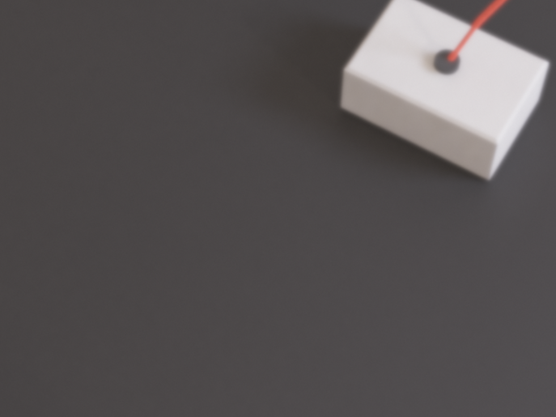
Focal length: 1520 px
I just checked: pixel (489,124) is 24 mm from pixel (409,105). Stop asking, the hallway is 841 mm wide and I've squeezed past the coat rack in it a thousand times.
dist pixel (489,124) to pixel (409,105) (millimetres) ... 24
